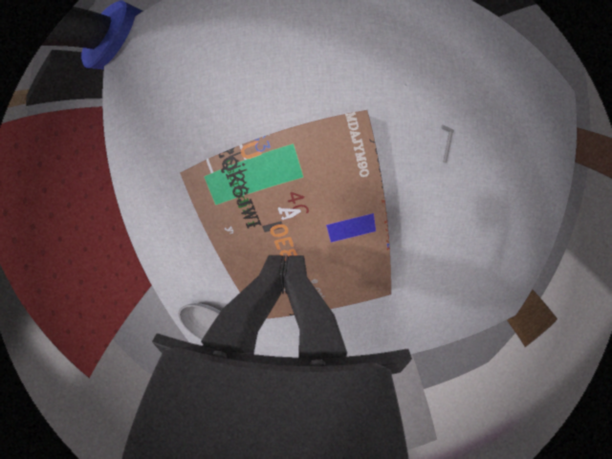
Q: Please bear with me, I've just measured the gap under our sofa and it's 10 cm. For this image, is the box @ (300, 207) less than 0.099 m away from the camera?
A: no
